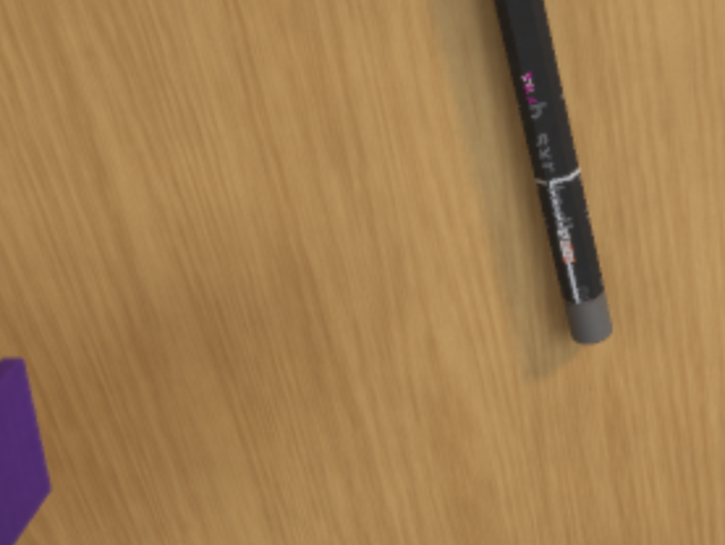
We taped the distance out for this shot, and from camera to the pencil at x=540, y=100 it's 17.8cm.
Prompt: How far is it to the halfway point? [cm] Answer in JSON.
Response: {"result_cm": 8.9}

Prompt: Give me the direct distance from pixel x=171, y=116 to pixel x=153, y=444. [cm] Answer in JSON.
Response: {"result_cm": 7.6}

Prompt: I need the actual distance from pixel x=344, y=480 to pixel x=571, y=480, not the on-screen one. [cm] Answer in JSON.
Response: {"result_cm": 5.2}

